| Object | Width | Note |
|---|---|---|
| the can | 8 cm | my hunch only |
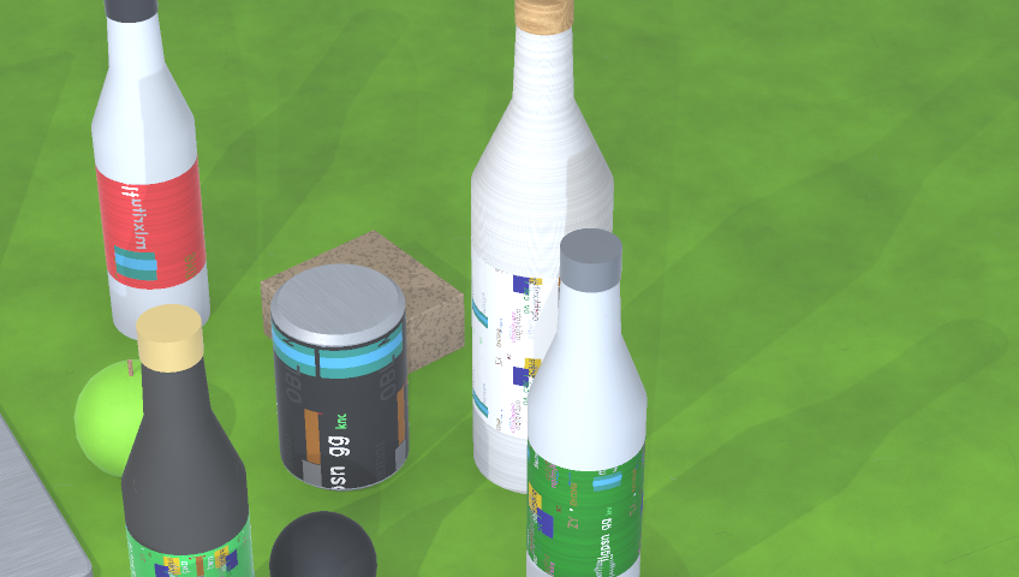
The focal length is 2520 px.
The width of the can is 7.2 cm.
